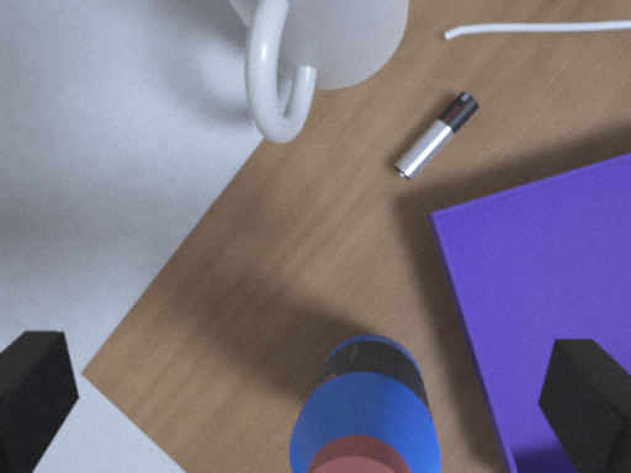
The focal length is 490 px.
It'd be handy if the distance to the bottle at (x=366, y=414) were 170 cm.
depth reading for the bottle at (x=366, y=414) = 14 cm
